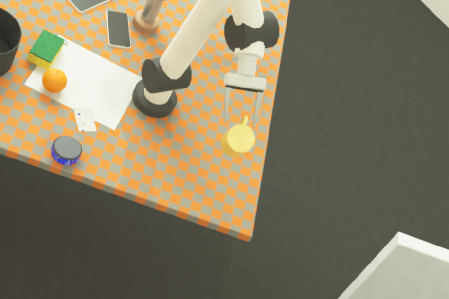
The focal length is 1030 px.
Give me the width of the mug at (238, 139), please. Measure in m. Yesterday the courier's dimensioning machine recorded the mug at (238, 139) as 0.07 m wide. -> 0.07
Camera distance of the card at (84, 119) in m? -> 2.94
